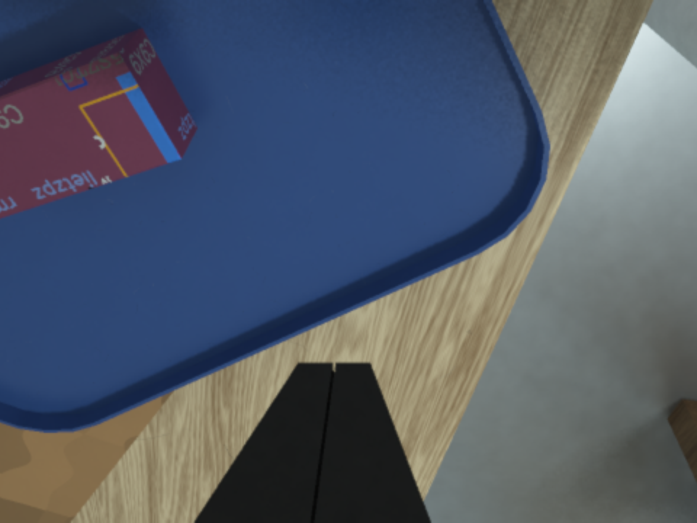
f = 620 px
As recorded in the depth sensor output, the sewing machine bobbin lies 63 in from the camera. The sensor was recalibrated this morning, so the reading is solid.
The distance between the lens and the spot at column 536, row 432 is 57.2 in.
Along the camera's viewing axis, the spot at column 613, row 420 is 55.9 in out.
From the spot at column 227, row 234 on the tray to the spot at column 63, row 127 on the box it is 3.1 in.
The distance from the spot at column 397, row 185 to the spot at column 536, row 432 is 53 in.
